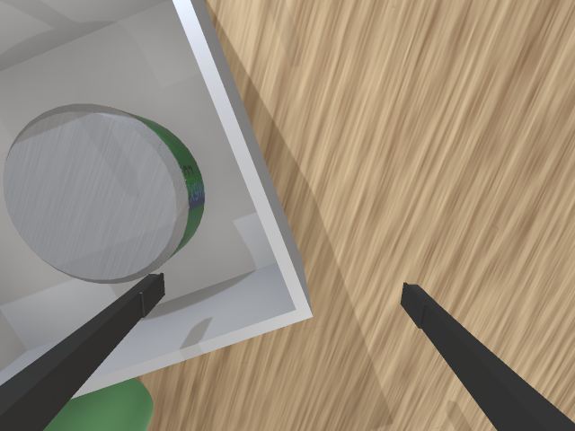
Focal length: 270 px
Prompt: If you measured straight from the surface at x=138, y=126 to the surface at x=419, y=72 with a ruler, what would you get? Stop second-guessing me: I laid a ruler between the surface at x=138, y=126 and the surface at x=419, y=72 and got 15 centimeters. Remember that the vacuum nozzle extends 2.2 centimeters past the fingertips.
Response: 15 centimeters

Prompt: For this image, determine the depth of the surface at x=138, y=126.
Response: roughly 12 centimeters

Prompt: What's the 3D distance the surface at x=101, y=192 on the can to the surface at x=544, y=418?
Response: roughly 16.1 centimeters

